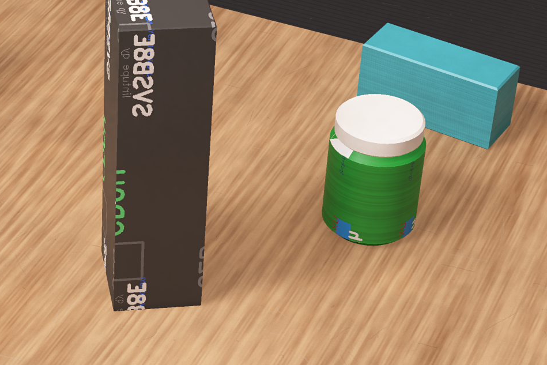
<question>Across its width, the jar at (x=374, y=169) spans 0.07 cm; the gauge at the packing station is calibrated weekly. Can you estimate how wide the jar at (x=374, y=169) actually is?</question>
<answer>That 0.07 cm doesn't fit this picture. I'd estimate 0.07 m.</answer>
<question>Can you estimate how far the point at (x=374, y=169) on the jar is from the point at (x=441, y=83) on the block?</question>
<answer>0.18 m</answer>
